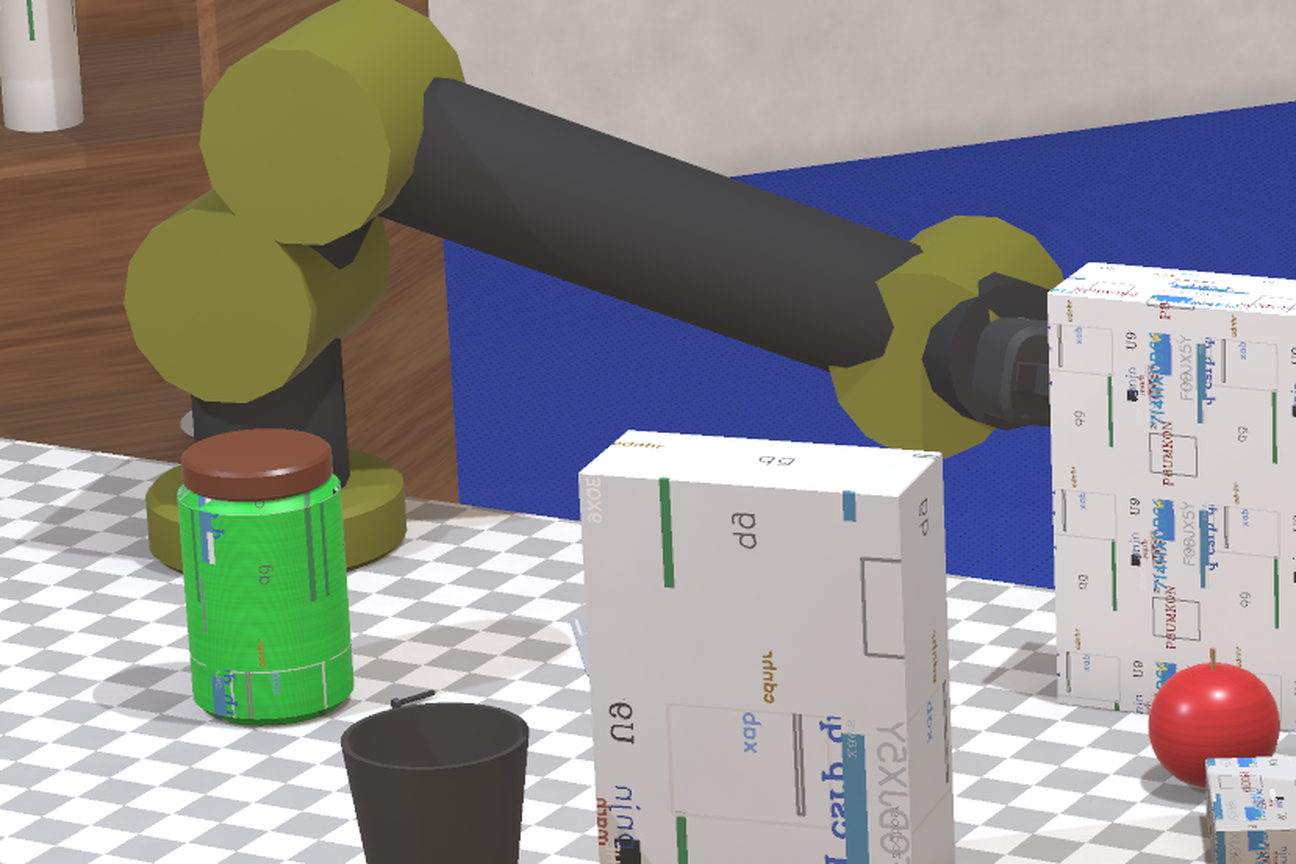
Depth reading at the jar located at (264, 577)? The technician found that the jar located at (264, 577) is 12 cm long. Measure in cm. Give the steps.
Real span ≈ 12.0 cm (as stated)
Opposite edges: (254, 430), (276, 723)
Span in the image = √((276 − 254)² + (723 − 430)²) = 294 px
Focal length ≈ 5870 px
Depth = focal length × real span / span in the image = 5870 × 12.0 / 294 = 239.6 cm
